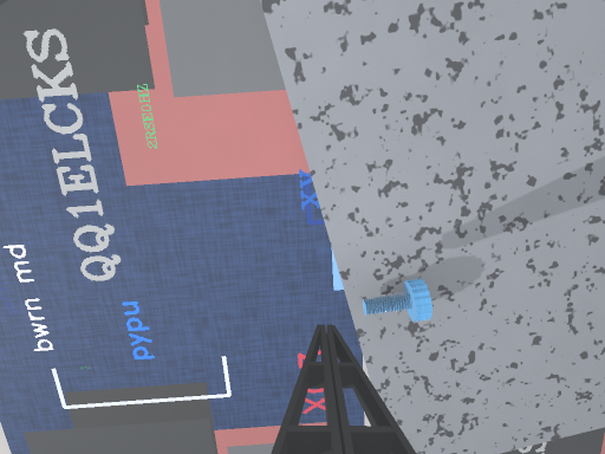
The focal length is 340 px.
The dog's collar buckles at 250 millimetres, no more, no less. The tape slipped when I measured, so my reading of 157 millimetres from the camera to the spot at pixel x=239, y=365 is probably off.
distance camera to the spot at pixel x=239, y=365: 180 millimetres
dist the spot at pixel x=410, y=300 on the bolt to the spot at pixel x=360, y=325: 31 millimetres
